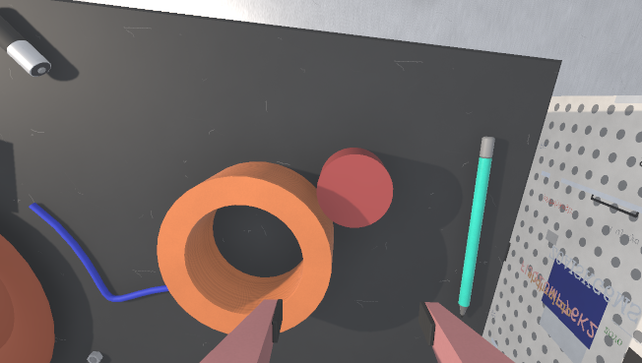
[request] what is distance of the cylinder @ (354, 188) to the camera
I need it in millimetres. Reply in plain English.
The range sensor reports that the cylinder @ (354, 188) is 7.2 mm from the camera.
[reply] I think there's been a mix-up: it looks like 216 mm, not 7.2 mm.
